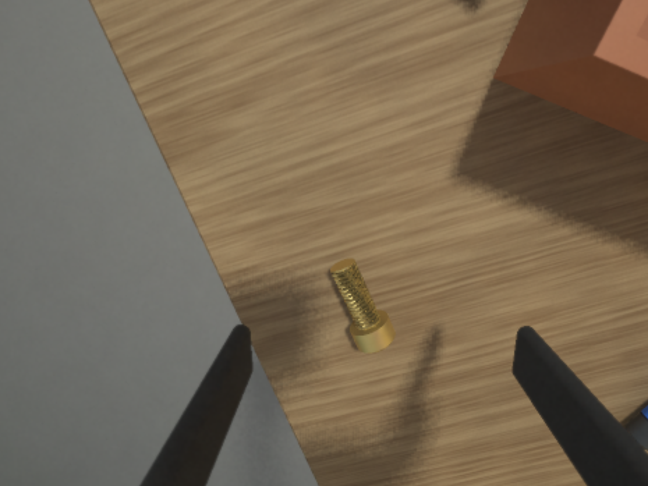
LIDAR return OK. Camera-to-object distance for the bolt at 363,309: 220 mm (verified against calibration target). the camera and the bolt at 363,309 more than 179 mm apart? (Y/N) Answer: Y
